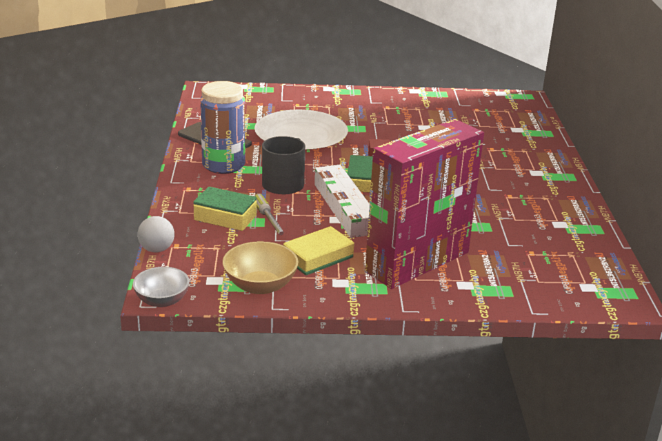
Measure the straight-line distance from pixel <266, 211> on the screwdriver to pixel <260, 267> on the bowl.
0.16 m.
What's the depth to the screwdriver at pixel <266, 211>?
1.62 m.
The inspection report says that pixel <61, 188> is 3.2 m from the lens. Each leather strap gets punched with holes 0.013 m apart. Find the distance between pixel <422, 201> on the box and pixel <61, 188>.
2.04 m.
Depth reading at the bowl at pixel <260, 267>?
1.5 m.
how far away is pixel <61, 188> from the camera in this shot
3.2 m.
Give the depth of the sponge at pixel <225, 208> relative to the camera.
1.6 m.
